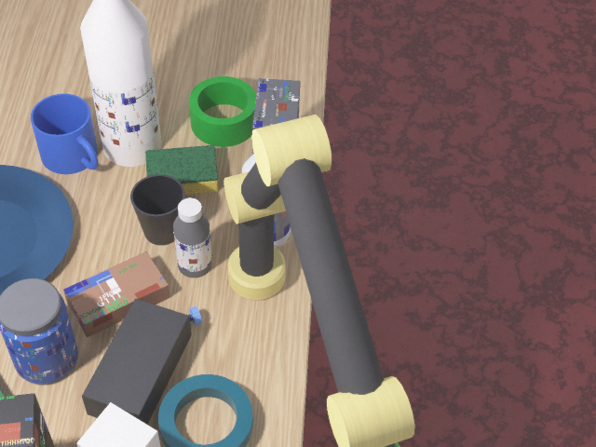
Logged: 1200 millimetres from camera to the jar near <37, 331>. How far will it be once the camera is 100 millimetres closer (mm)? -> That would be 1100 millimetres.
